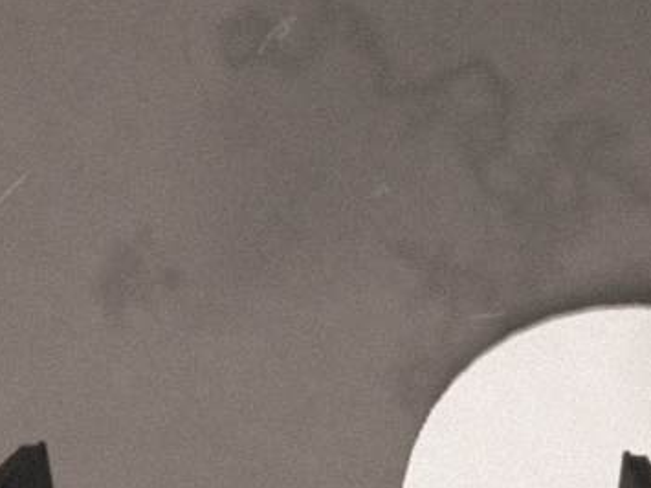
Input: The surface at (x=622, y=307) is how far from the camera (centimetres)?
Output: 13.7 cm.
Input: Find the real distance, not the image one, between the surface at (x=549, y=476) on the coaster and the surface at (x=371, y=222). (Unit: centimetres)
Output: 5.7 cm.
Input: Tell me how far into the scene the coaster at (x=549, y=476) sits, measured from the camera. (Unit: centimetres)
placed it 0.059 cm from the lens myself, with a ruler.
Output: Roughly 14.3 cm. The 0.059 cm figure must have the wrong number or unit.
